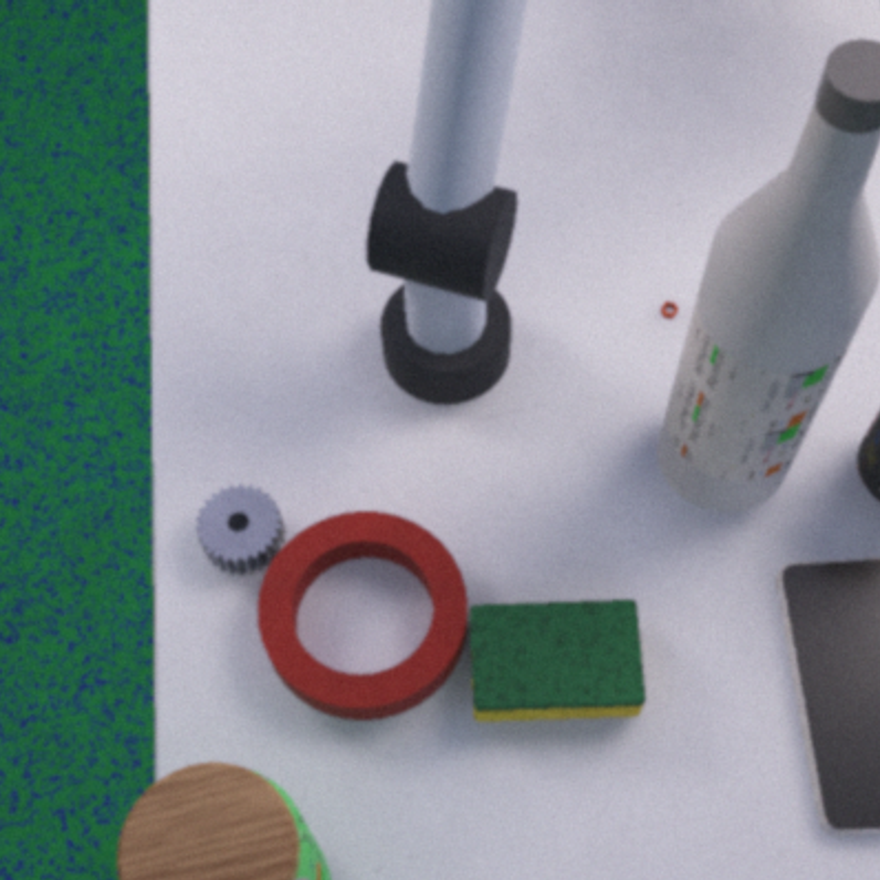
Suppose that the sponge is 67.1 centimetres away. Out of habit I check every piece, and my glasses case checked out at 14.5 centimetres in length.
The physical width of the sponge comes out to 6.1 centimetres.
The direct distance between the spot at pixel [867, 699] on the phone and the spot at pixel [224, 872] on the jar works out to 34.8 centimetres.
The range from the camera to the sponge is 67.1 centimetres.
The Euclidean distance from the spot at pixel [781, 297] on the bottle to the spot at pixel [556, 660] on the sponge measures 22.1 centimetres.
